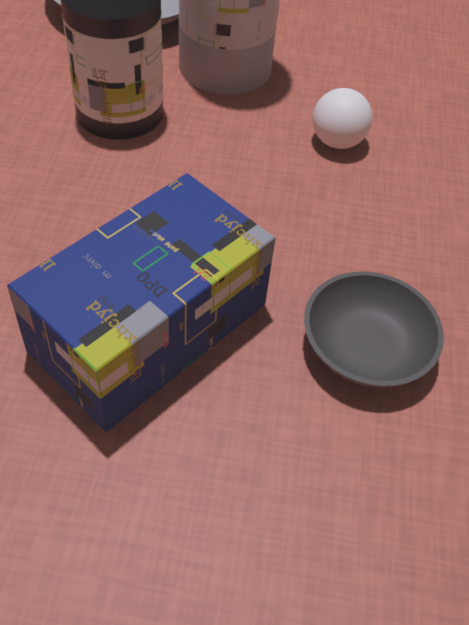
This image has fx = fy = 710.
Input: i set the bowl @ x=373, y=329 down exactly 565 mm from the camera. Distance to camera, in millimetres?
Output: 565 mm
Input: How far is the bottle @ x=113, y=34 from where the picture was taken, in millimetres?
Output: around 600 mm
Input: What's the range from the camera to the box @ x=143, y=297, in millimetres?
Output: around 474 mm
